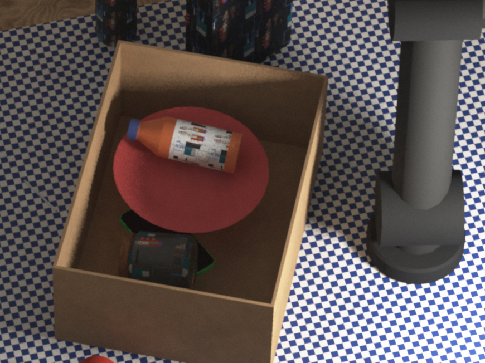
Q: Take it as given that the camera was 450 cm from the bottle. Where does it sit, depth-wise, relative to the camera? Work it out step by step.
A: Depth = 450.0 cm (given)
There's nothing to calculate: the depth is 450.0 cm.
